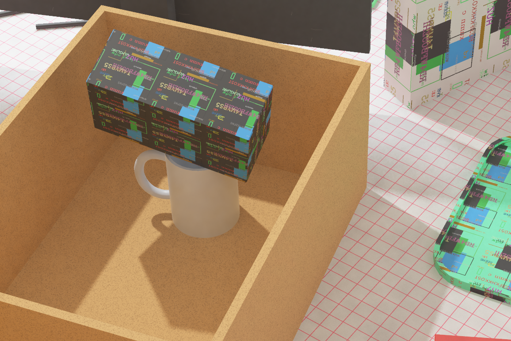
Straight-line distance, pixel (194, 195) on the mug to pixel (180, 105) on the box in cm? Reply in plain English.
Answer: About 12.9 centimeters.
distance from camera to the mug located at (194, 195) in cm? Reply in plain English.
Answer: Close to 123.4 centimeters.
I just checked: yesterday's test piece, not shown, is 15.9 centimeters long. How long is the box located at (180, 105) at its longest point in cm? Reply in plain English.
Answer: Around 18 centimeters, longest side.
